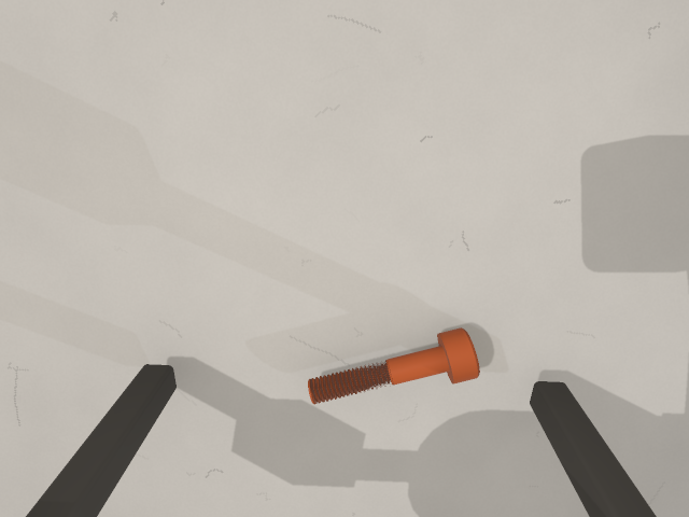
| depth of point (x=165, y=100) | 119 millimetres. |
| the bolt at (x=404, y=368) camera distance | 119 millimetres. |
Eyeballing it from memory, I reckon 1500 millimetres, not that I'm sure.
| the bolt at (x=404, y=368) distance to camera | 119 millimetres. |
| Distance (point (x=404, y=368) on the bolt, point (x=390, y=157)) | 63 millimetres. |
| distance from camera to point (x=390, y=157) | 121 millimetres. |
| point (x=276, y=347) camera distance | 130 millimetres. |
